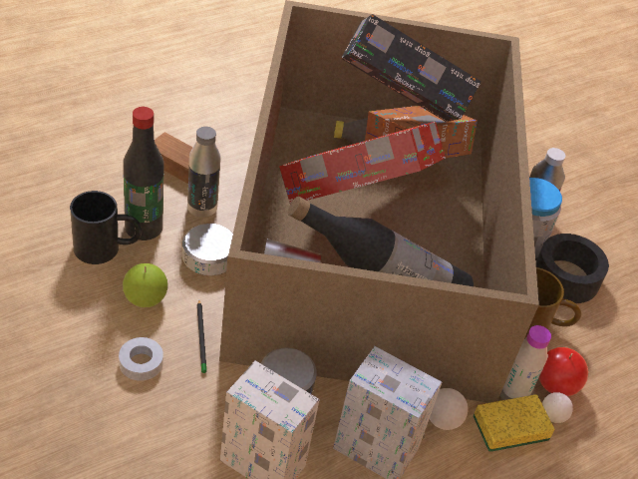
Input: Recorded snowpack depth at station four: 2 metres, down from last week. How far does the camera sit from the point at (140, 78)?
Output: 1.84 metres.
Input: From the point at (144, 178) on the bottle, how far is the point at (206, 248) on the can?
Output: 0.15 metres.
